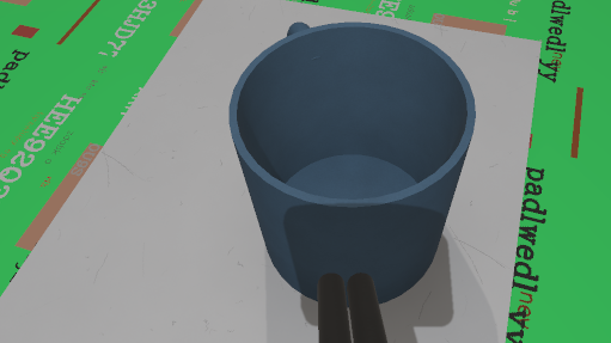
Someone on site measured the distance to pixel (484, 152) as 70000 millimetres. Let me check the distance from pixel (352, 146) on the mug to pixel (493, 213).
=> Close to 83 millimetres.
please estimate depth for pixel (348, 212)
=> Pixel (348, 212) sits about 168 millimetres away.
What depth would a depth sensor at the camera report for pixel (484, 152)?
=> I think there's been a mix-up: it looks like 288 millimetres, not 70000 millimetres.
